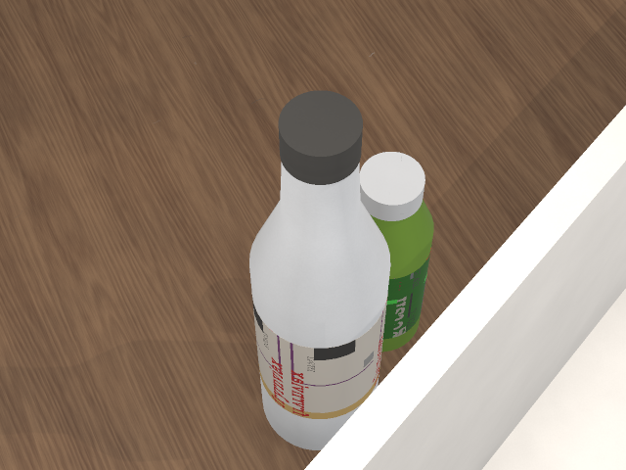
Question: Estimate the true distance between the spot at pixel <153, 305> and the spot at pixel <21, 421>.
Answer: 0.094 m

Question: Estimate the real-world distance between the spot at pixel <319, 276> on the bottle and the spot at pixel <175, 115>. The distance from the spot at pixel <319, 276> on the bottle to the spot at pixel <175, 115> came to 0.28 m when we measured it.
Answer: 0.28 m

